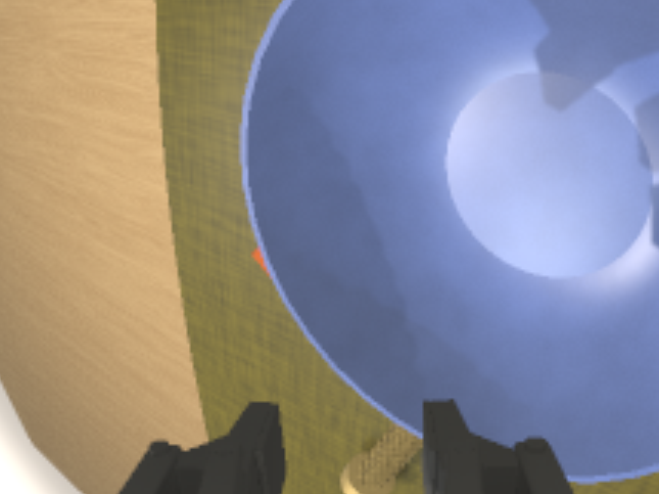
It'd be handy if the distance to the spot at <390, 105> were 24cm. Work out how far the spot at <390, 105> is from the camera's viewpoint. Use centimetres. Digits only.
20.5
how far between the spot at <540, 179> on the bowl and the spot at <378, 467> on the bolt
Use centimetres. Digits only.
18.3
